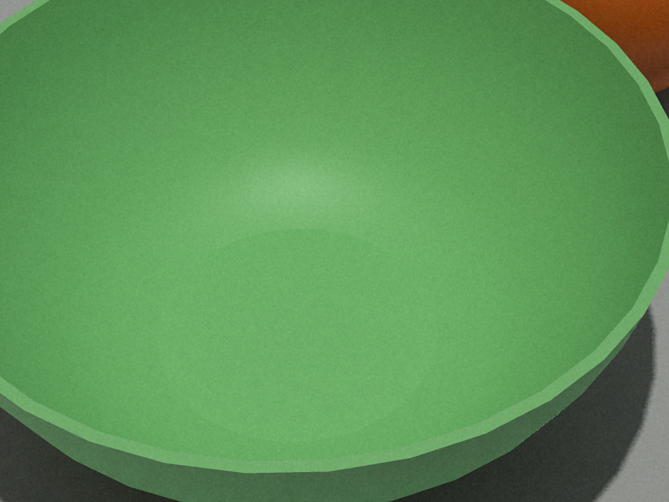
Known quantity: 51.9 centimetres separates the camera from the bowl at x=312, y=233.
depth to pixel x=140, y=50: 51.2 centimetres
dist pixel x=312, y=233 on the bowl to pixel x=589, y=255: 10.6 centimetres
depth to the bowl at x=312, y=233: 51.9 centimetres
